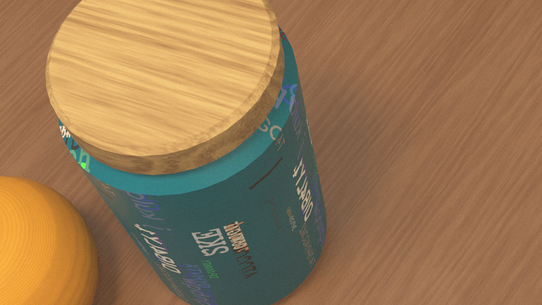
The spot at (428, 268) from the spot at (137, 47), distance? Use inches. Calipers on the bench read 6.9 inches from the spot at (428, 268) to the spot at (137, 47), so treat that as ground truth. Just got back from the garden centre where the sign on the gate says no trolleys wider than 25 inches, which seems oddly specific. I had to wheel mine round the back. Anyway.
Using the given value, 6.9 inches.
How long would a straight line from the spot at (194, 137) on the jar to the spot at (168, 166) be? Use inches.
Straight line: 0.6 inches.
